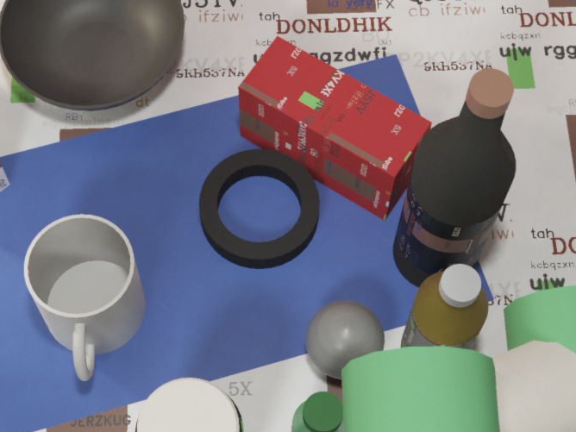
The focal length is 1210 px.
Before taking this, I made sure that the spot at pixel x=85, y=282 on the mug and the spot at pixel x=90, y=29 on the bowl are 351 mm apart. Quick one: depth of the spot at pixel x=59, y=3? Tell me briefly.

1567 mm from the camera.

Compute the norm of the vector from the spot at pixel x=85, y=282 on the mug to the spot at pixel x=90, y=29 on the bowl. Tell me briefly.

351 mm, as you mentioned.

